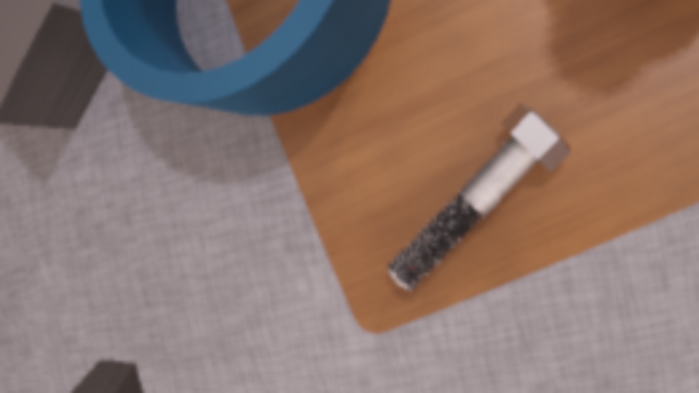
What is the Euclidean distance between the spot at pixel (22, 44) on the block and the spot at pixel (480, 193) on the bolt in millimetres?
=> I'd say 161 mm.
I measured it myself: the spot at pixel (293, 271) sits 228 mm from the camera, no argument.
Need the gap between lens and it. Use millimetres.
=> It's 228 mm.
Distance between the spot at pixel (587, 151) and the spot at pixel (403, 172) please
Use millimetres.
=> Straight line: 60 mm.
